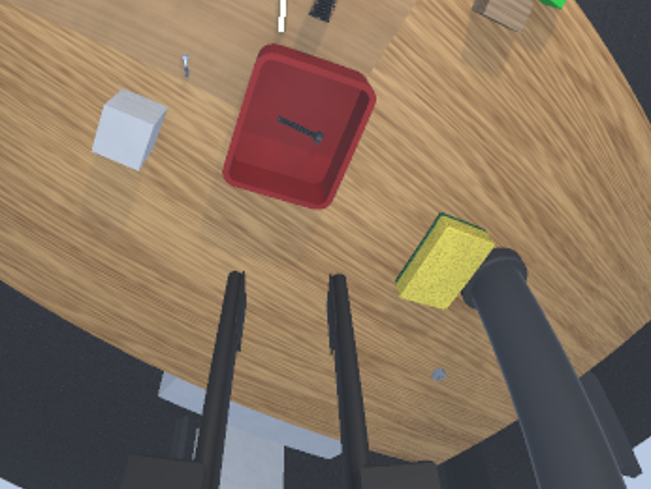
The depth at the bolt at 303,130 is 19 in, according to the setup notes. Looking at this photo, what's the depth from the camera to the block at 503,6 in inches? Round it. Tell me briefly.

That's 15 in.

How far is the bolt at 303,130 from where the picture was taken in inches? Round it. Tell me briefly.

Depth: 19 in.

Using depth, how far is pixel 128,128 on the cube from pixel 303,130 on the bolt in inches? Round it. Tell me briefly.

8 in

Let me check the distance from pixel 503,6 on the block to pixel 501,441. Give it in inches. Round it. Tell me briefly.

Straight line: 135 in.

